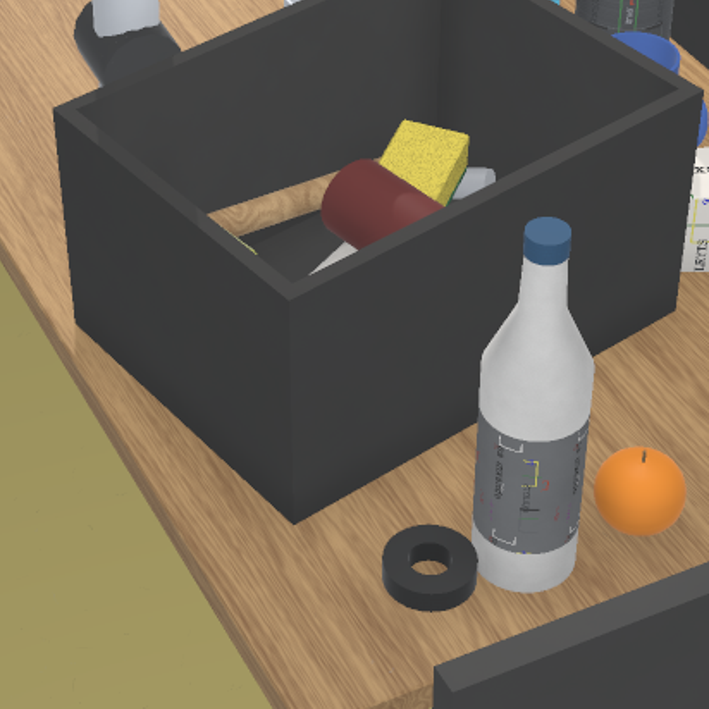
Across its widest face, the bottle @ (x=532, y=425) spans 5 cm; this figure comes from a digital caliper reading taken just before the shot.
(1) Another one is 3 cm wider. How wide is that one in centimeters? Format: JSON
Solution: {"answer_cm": 8}
